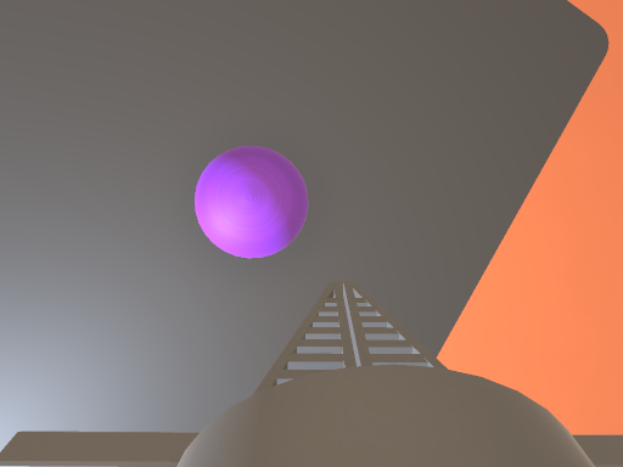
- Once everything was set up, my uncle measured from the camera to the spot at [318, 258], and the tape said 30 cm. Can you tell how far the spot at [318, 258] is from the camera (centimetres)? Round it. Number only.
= 30
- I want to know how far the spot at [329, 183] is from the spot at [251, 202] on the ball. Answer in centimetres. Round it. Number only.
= 11
